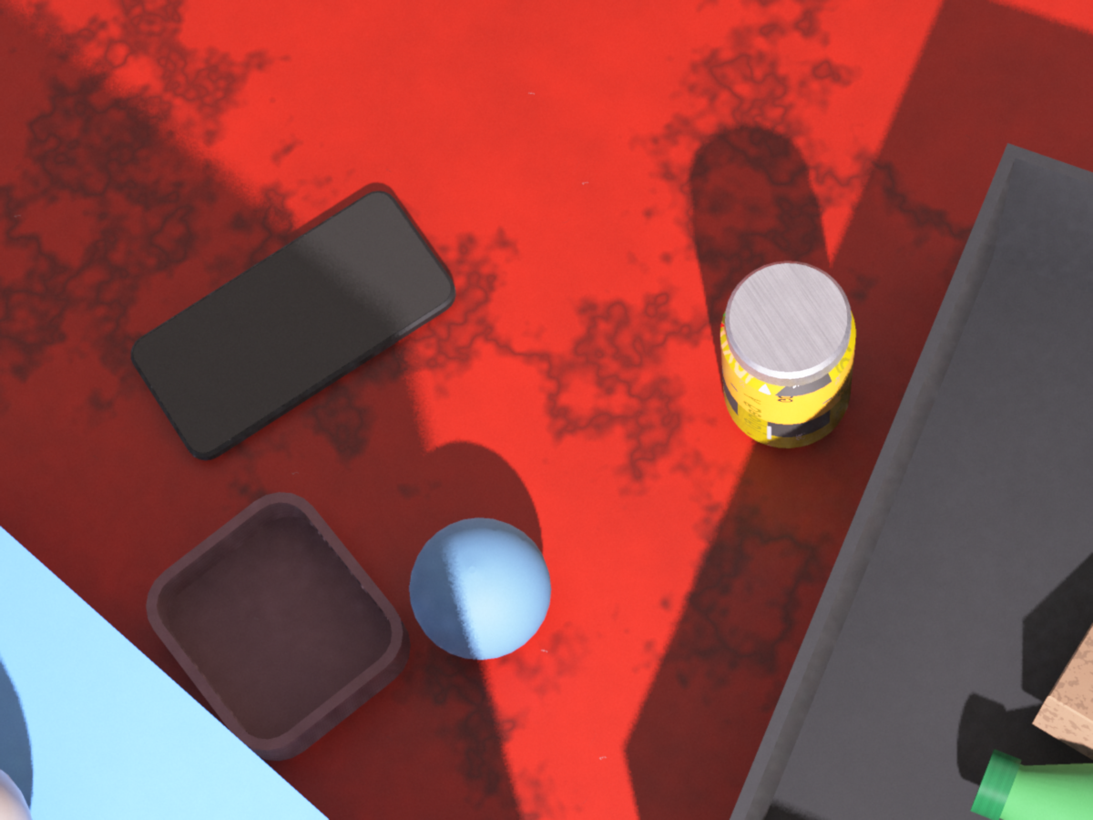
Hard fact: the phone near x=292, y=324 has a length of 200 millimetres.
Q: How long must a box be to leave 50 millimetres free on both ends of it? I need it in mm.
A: 300 millimetres.
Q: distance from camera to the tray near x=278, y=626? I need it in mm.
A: 1485 millimetres.
